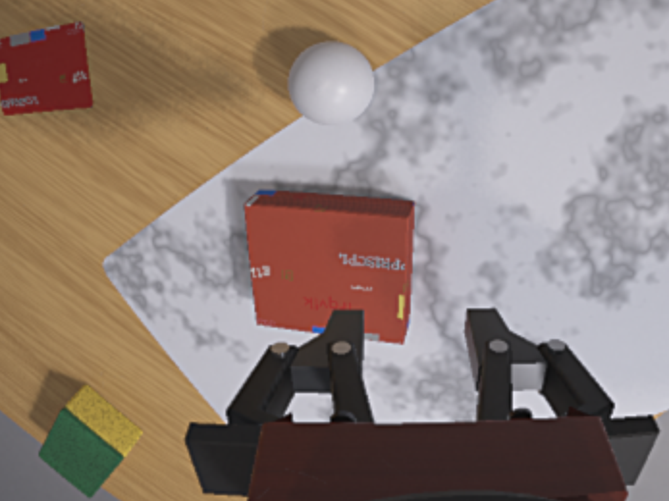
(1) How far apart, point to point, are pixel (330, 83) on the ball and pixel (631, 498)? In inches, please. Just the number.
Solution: 59.4
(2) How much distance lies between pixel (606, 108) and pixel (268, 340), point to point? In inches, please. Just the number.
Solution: 9.5
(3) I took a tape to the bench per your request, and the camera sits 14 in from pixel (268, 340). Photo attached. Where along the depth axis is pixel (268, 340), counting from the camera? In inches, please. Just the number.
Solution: 14
